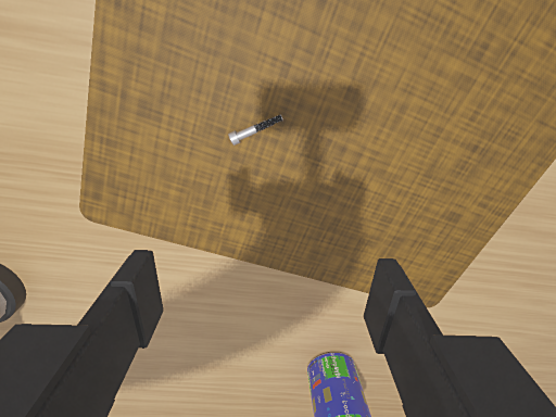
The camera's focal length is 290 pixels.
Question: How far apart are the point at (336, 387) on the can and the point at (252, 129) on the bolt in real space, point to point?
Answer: 346 mm

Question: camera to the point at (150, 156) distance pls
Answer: 283 mm

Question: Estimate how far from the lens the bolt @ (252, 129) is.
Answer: 268 mm

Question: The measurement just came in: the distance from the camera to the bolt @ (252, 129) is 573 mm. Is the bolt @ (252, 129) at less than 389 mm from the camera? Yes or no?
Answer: no

